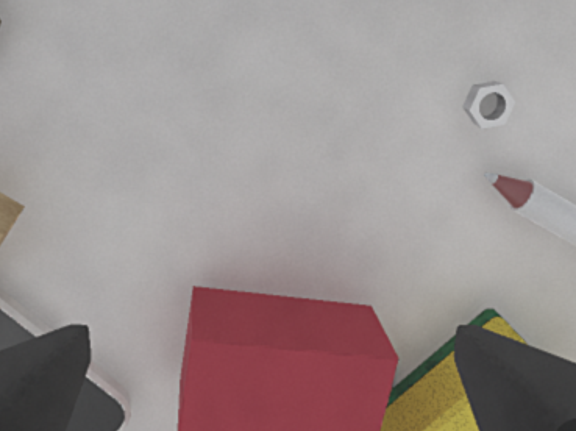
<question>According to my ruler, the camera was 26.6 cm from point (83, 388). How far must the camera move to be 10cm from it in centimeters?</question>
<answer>16.6</answer>
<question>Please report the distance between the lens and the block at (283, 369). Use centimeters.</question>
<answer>23.5</answer>
